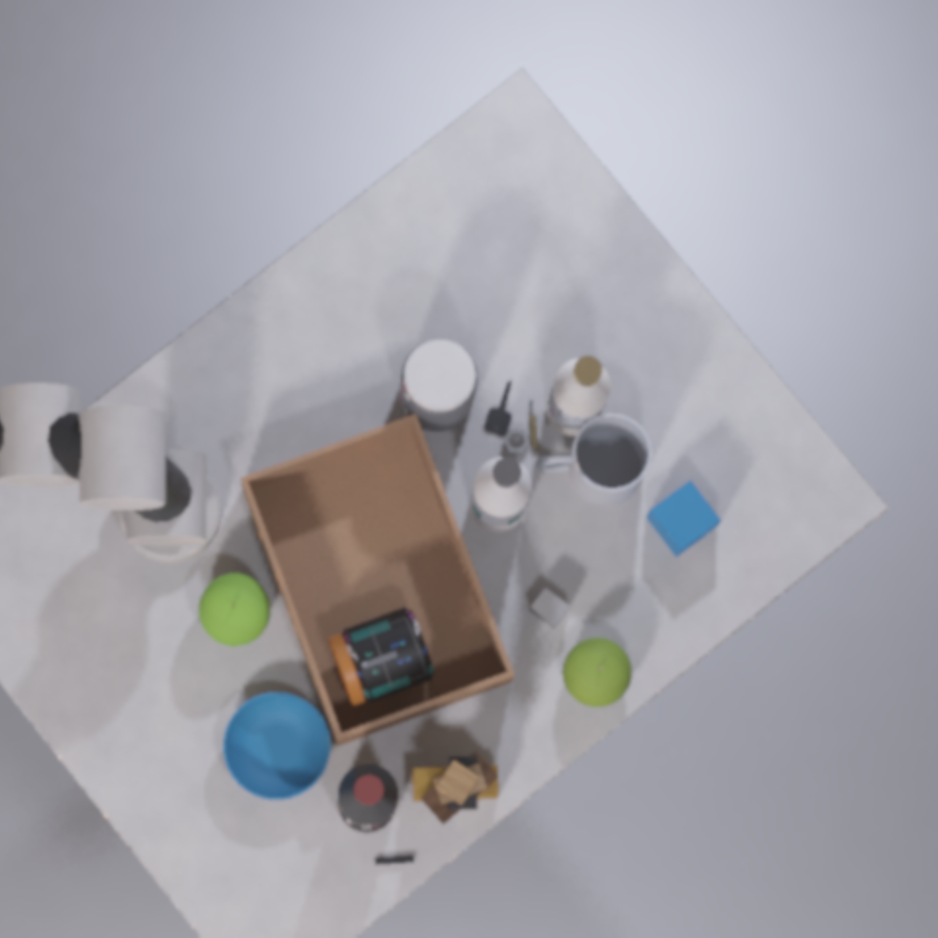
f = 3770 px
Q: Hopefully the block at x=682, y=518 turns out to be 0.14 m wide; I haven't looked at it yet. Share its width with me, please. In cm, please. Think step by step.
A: Depth ≈ 404.3 cm
Opposite edges: (661, 535), (706, 501)
Size in the image = √((706 − 661)² + (535 − 501)²) = 56 px
Real size = depth × size in the image / focal length = 404.3 × 56 / 3770 = 6.0 cm
